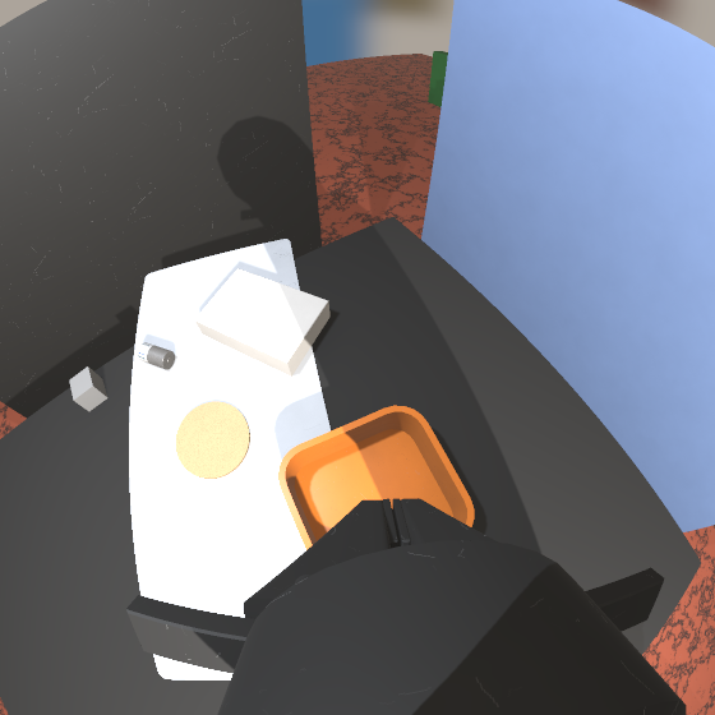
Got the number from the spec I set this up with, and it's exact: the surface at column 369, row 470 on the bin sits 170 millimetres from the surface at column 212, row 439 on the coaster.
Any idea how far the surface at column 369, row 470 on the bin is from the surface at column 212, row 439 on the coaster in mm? That's given as 170 millimetres.
